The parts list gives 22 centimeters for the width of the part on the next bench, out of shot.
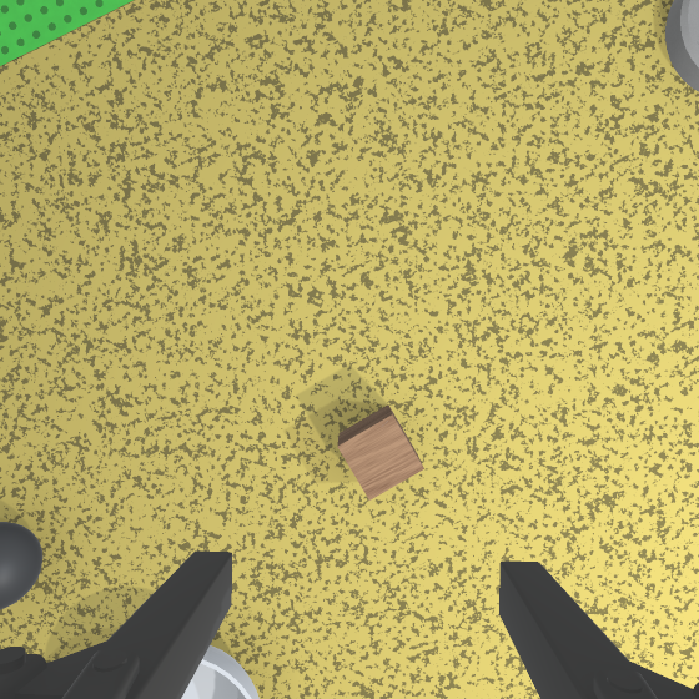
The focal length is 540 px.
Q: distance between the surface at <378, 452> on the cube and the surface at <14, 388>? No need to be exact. 26 centimeters
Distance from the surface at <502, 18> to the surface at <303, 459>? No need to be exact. 33 centimeters
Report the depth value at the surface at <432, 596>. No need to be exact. 39 centimeters
